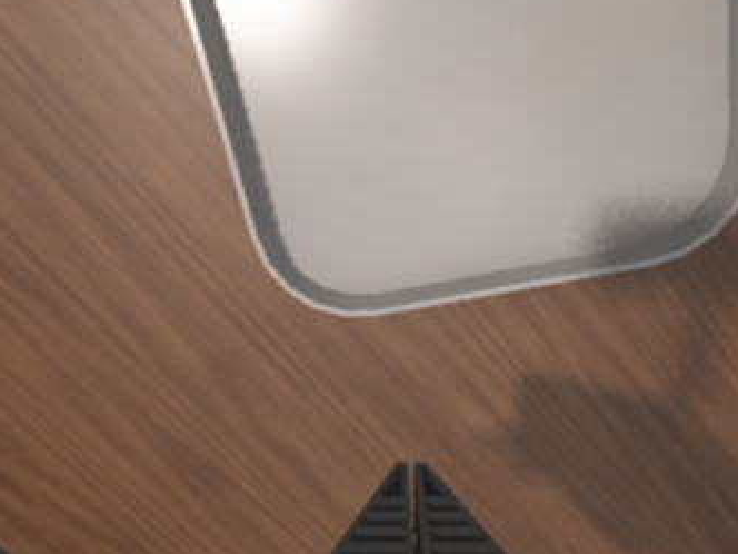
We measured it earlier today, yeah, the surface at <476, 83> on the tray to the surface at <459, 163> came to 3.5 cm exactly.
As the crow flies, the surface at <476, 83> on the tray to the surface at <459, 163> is 3.5 cm.
